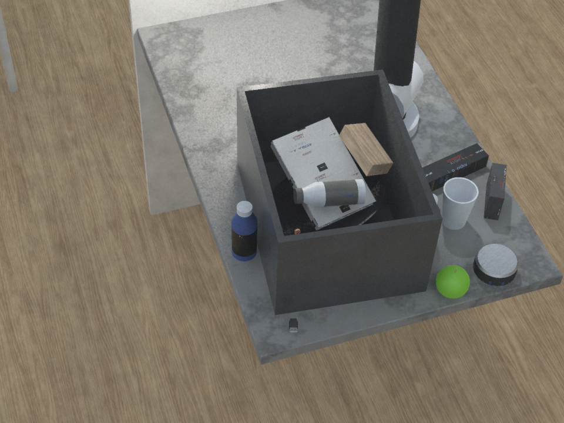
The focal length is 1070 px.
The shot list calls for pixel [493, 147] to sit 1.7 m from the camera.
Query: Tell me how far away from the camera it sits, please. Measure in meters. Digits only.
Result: 3.3
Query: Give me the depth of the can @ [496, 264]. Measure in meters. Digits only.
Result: 2.1
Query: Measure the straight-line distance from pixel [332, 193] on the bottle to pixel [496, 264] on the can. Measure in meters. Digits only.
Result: 0.4
